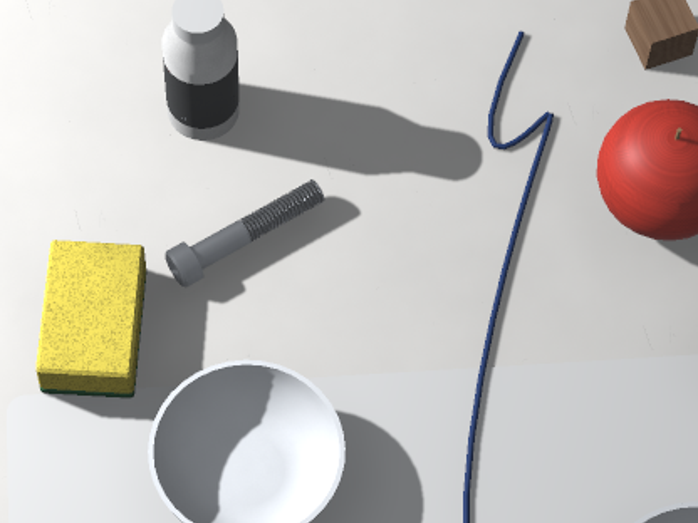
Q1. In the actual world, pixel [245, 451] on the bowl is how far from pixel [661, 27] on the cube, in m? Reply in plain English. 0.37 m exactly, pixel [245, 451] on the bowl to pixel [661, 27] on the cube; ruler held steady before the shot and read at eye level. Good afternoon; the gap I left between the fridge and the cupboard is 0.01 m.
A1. Using the given value, 0.37 m.

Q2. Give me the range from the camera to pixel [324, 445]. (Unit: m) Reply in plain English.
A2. 1.46 m.

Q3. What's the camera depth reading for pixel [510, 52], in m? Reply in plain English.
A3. The camera is 1.59 m from pixel [510, 52].

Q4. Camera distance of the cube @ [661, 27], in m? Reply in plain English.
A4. 1.57 m from the camera.

